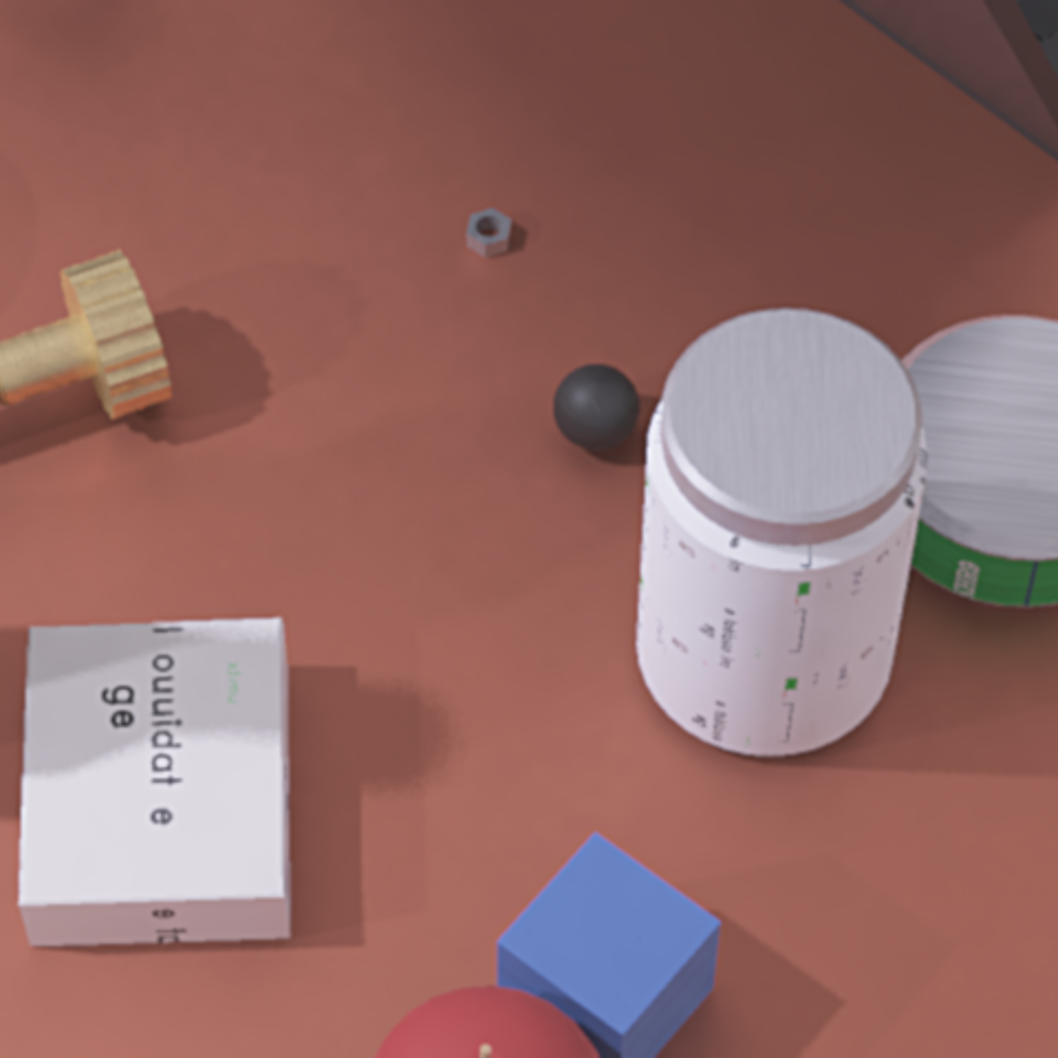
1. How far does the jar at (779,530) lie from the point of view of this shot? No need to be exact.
91 centimeters
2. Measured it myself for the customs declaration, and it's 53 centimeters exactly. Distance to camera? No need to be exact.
53 centimeters
